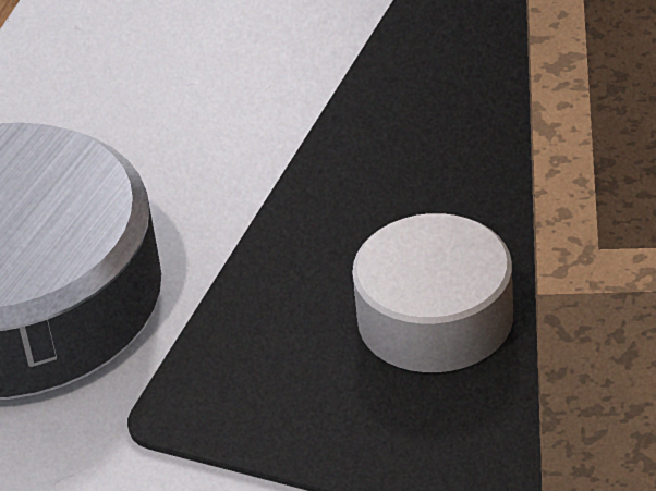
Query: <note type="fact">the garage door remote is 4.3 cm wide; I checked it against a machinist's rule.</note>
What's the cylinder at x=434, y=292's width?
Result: Just about 4.3 cm.
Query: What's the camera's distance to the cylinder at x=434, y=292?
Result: That's 62.8 cm.
